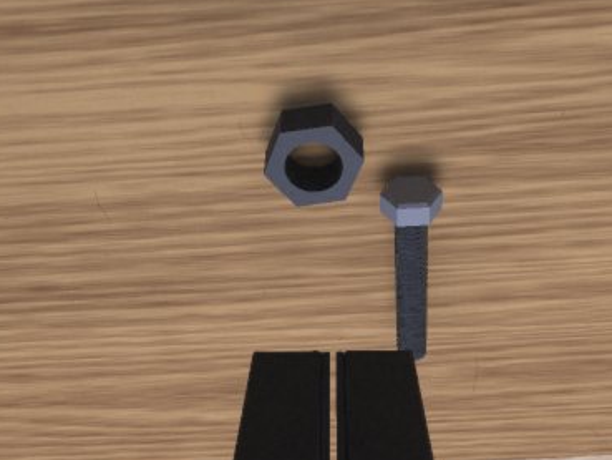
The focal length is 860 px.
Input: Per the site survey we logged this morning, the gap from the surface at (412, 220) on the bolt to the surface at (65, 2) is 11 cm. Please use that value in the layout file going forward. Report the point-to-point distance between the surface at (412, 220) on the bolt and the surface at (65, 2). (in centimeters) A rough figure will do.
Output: 11 cm
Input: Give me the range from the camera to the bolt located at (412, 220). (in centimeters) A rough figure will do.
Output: 25 cm
